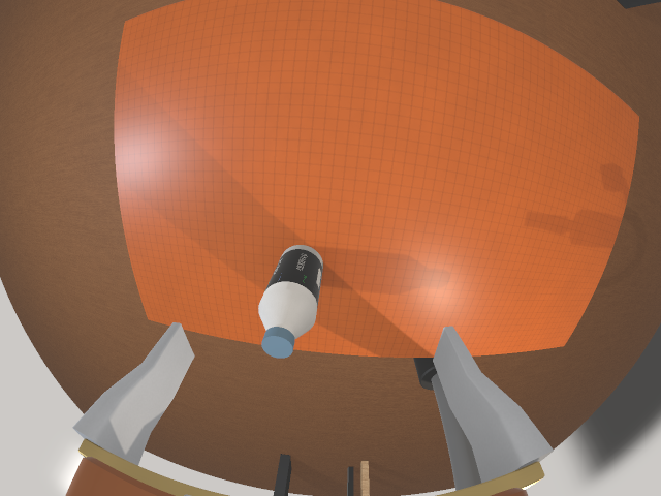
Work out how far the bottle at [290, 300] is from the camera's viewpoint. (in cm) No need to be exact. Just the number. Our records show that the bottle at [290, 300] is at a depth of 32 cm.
32
